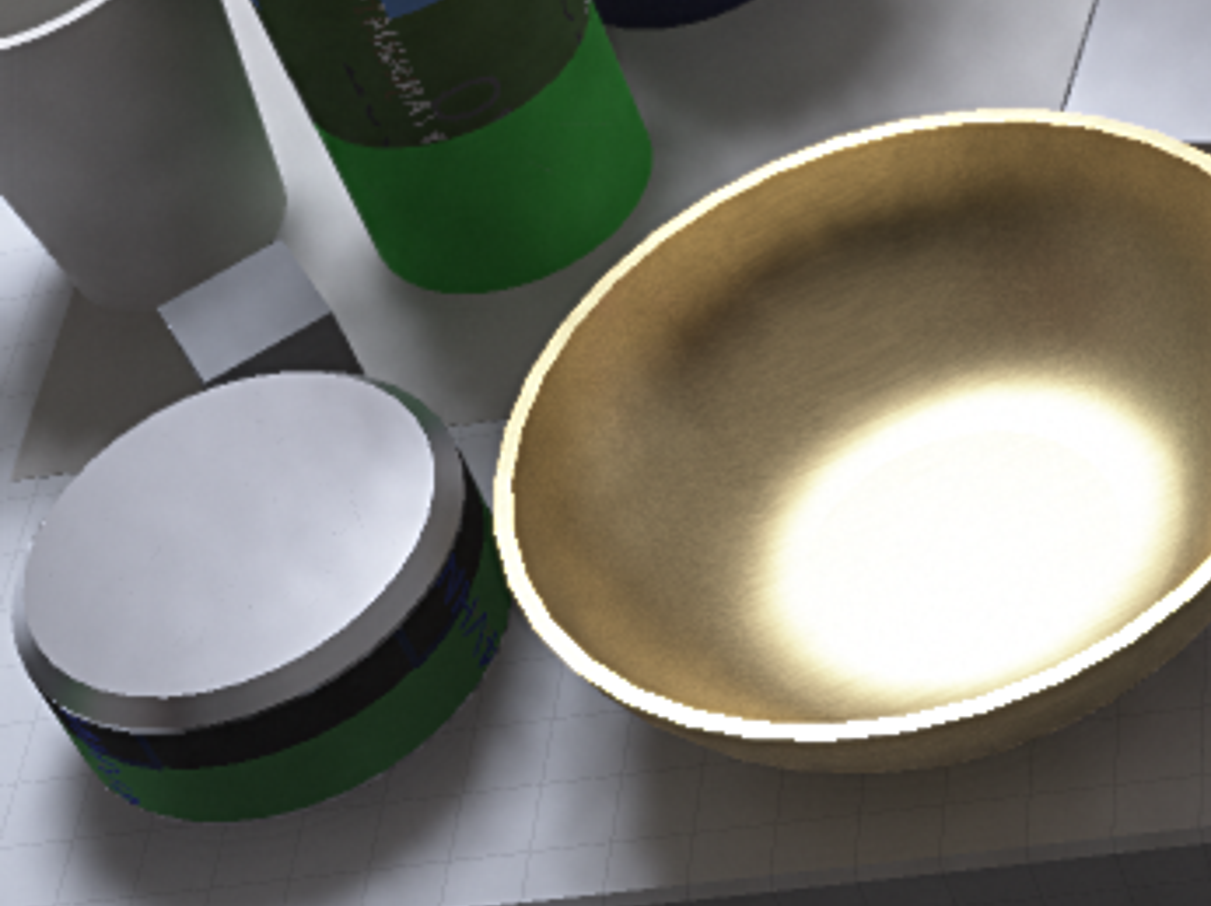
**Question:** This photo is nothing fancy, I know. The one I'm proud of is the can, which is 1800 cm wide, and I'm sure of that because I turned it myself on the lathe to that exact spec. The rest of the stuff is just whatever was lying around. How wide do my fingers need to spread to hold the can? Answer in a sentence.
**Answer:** It looks closer to 8.2 cm, so I'd double-check that 1800 cm.

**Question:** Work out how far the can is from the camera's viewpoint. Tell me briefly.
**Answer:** Roughly 67.7 cm from the viewpoint.

